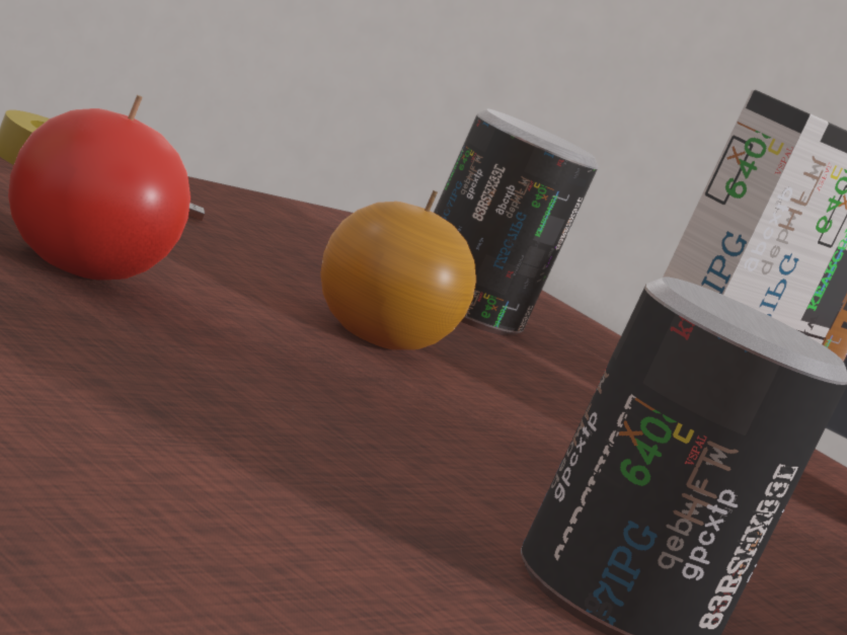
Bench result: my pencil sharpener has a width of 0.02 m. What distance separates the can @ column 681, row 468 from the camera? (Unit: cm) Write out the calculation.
True size ~ 7.2 cm
Edge pixels: (581, 422), (778, 520)
Size in the image = sqrt((778 - 581)**2 + (520 - 422)**2) = 220 px
Focal length ~ 1690 px
Depth = focal length * true size / size in the image = 1690 * 7.2 / 220 = 55.3 cm
